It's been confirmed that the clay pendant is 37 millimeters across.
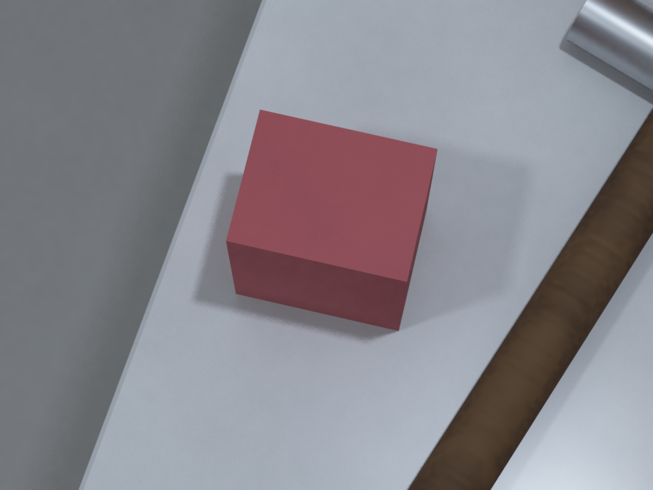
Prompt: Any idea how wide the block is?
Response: 64 millimeters

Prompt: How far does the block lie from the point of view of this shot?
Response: 644 millimeters

